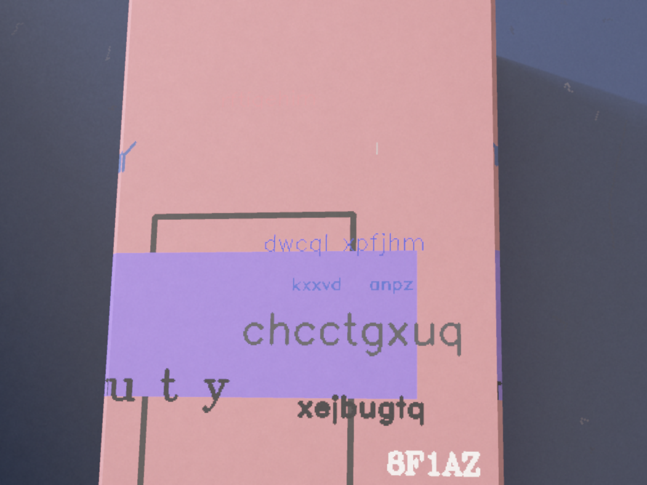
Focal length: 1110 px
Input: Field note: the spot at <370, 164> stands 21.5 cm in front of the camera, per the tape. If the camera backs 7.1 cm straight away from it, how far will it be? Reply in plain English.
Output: It works out to 28.6 cm.
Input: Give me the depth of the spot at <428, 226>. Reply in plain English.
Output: 21.1 cm.
